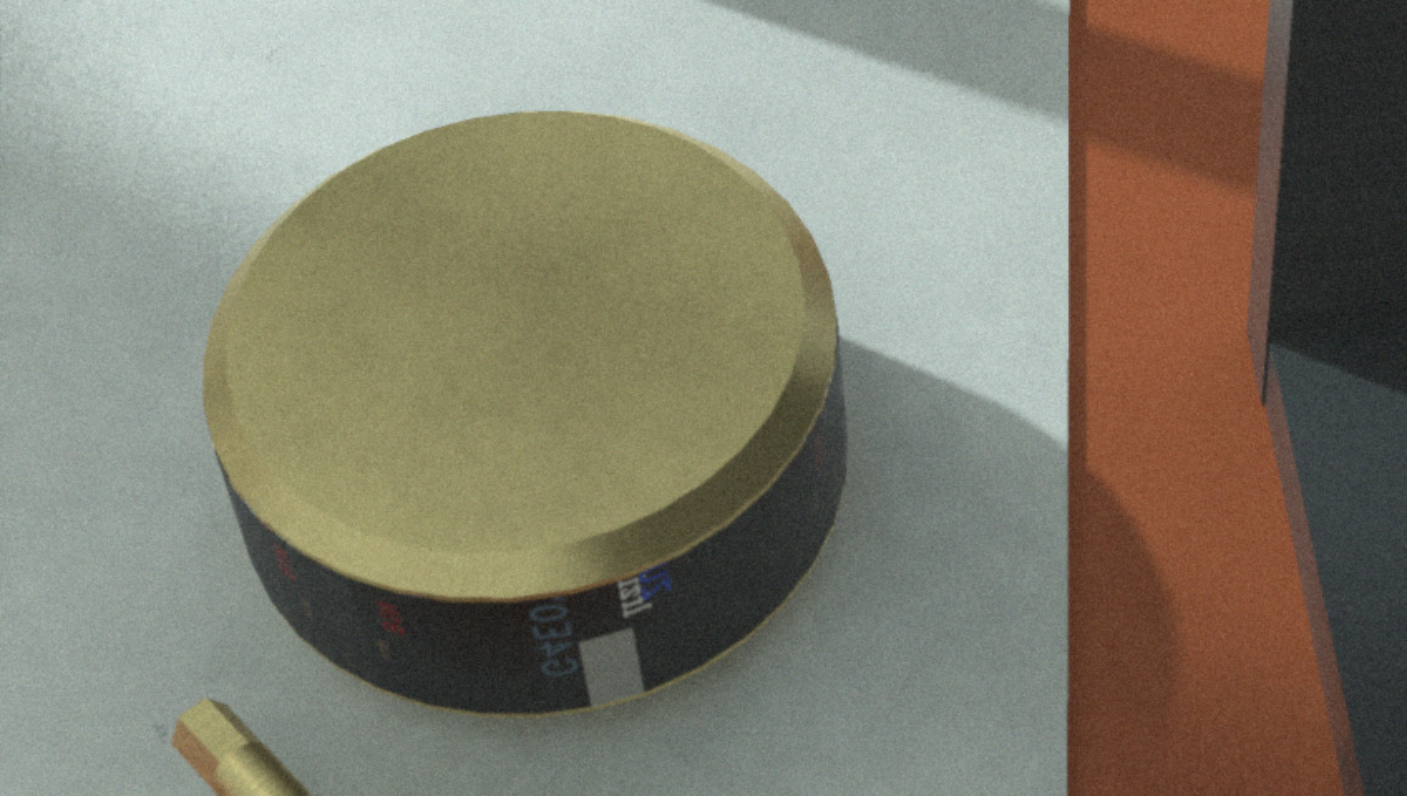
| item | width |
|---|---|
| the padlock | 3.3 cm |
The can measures 8.2 cm across.
